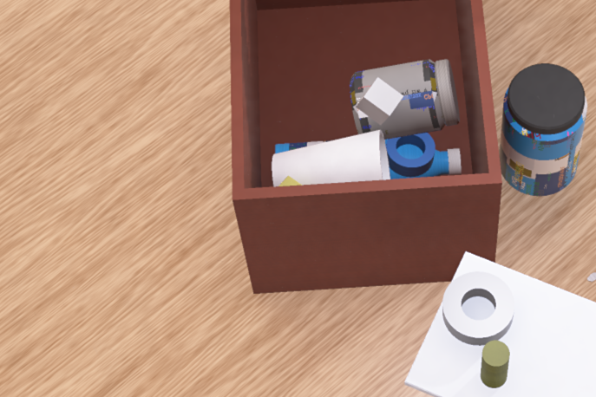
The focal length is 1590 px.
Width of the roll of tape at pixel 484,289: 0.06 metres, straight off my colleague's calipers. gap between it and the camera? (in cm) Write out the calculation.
Physical size ≈ 6.0 cm (given)
Opposite edges: (442, 308), (514, 308)
Size in the image = 514 − 442 = 72 px
Depth = focal length × physical size / size in the image = 1590 × 6.0 / 72 = 132.5 cm
